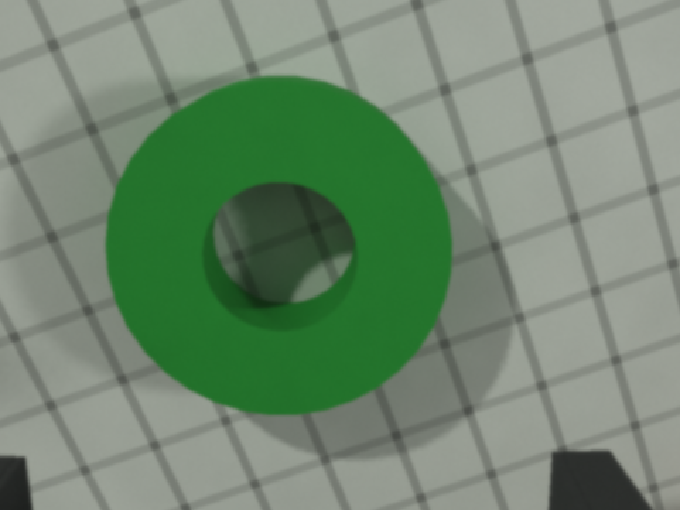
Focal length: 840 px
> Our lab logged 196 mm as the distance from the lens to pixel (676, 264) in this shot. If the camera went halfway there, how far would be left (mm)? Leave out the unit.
98
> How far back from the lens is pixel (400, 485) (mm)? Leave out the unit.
210
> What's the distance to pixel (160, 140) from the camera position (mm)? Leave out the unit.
168
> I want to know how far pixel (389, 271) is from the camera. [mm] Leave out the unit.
176
